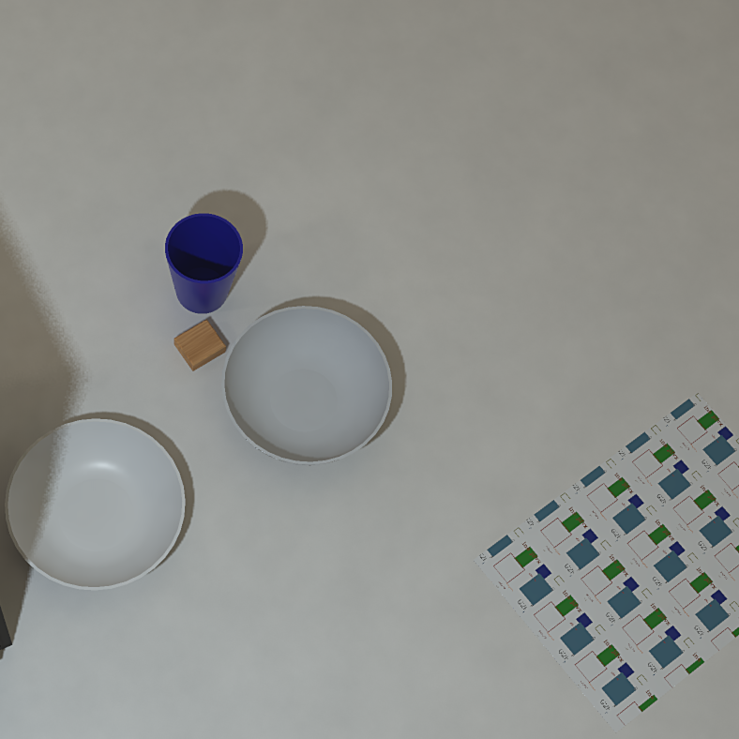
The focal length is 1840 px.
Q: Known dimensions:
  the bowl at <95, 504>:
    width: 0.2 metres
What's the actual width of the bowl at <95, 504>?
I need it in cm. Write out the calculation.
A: Physical size = 20.0 cm, as given
So the width is 20.0 cm.
